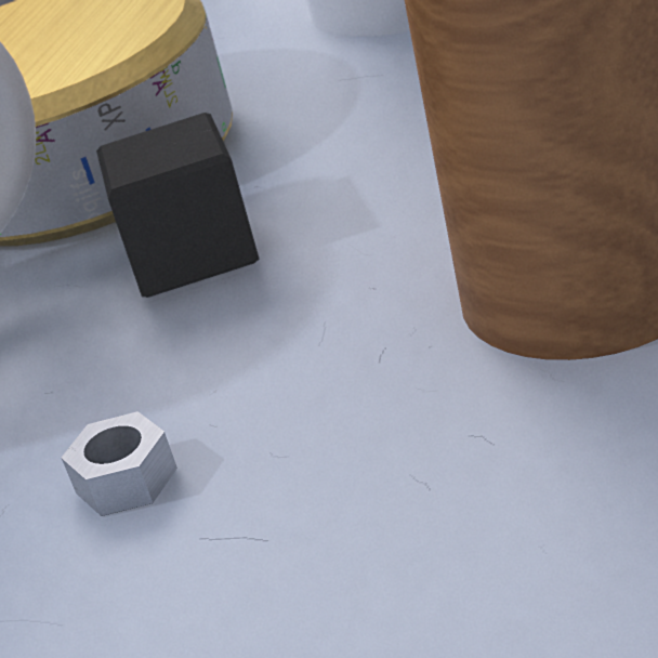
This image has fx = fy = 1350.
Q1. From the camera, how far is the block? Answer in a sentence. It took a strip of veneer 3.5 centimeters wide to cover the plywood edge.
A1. Measured from the camera, the block is 27.5 centimeters away.

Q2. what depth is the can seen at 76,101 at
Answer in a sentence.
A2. In camera coordinates, the can seen at 76,101 has a depth of 30 centimeters.

